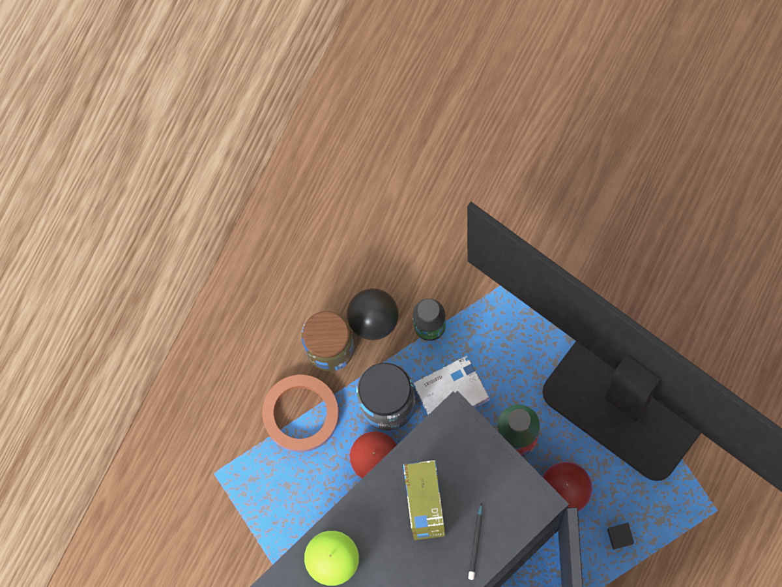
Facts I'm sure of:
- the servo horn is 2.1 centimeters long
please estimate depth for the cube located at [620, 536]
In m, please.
3.66 meters from the camera.

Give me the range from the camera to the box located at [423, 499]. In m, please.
I'd say 3.2 meters.

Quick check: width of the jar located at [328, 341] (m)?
Around 0.07 meters across.

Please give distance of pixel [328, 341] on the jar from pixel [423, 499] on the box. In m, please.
Looks like 0.49 meters.

